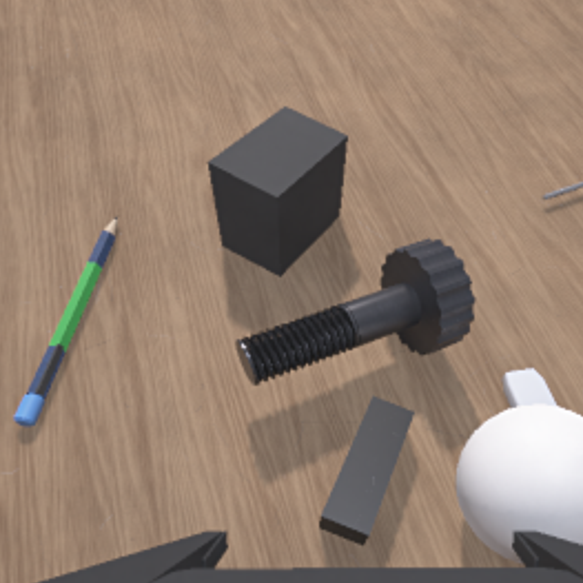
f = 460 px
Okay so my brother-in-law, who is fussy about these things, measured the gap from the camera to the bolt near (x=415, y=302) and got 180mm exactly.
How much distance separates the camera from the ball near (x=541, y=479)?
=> 108mm
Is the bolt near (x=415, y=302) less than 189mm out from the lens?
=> Yes
